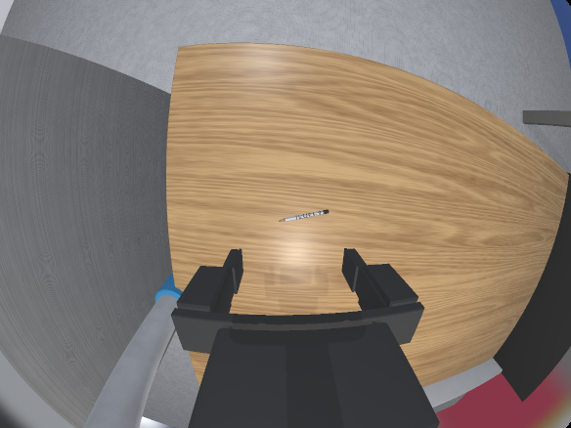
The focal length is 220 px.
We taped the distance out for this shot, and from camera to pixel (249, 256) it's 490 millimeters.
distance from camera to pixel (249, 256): 490 millimeters
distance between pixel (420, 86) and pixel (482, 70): 1875 millimeters
